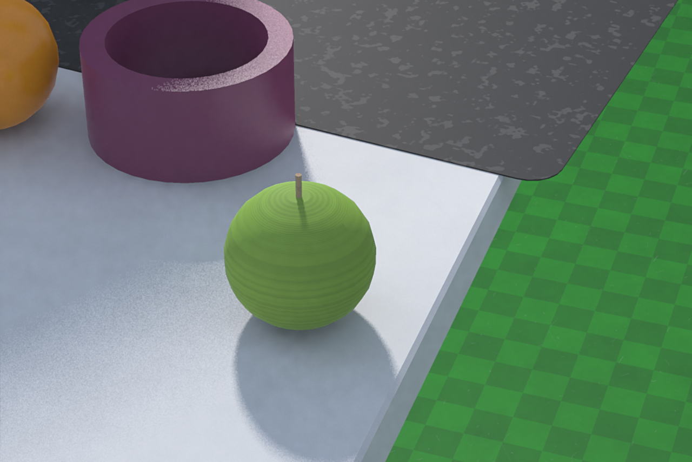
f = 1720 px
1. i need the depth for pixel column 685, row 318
2048 millimeters
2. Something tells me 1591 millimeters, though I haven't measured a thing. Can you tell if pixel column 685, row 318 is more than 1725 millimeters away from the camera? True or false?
true
